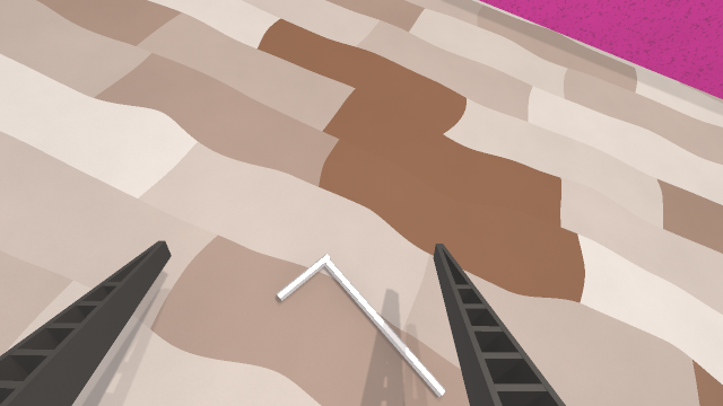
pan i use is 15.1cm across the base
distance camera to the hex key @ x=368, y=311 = 13.5cm
